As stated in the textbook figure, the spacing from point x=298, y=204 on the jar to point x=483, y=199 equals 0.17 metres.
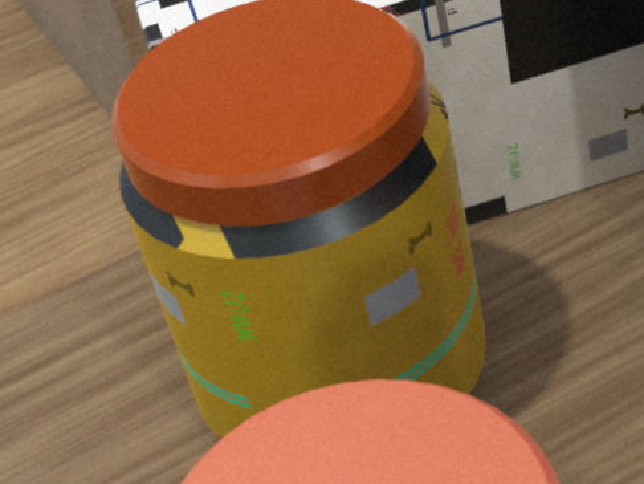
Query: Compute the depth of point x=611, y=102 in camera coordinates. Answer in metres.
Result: about 0.581 metres
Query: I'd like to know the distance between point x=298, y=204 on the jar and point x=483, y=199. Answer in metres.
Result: 0.17 metres
